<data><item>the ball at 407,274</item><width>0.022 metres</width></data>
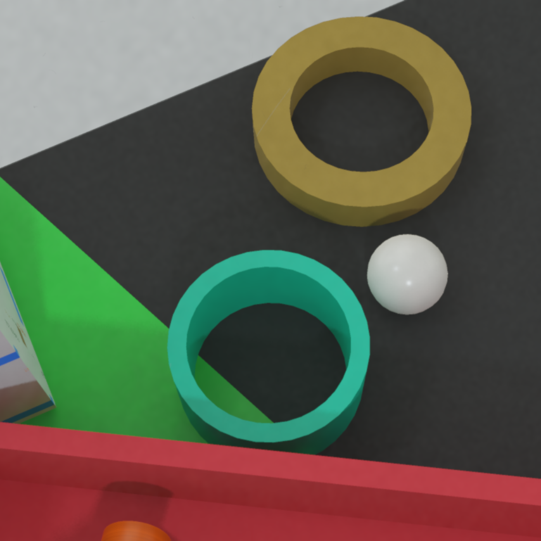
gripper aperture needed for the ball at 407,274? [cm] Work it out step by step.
Physical size = 2.2 cm (from the question)
No estimate is needed, so the answer is 2.2 cm.
